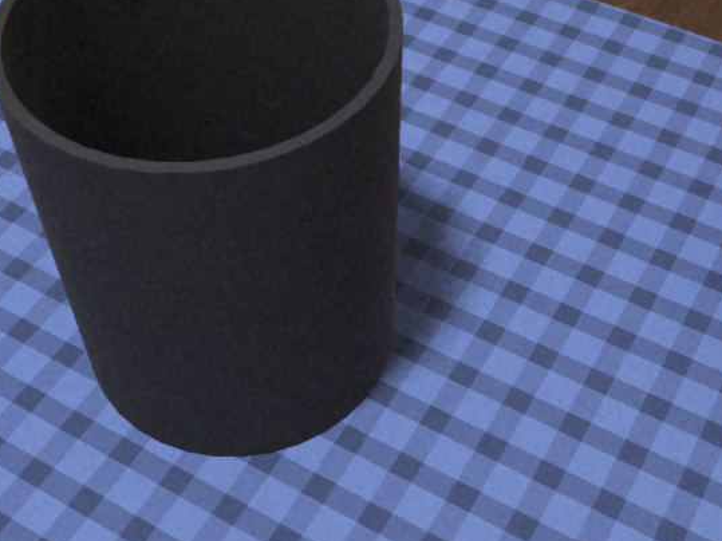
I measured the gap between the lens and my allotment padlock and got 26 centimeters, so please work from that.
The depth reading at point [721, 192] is 37 centimeters.
